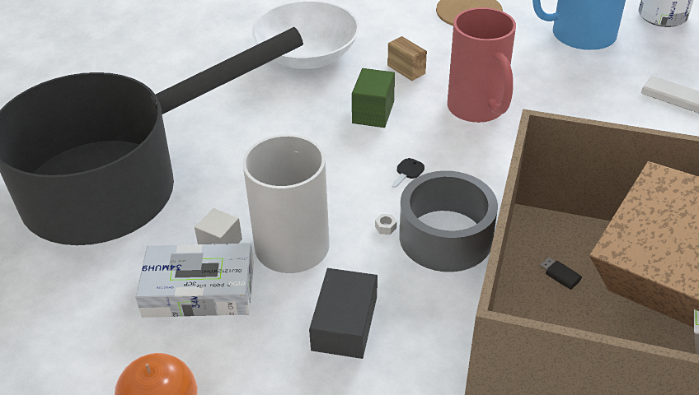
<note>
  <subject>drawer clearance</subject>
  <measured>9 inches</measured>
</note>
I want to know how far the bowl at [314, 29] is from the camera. About 43.3 inches.
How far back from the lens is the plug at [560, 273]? About 30.6 inches.
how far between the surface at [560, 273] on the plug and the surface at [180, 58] About 22.6 inches.
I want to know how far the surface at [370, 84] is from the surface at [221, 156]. About 7.5 inches.
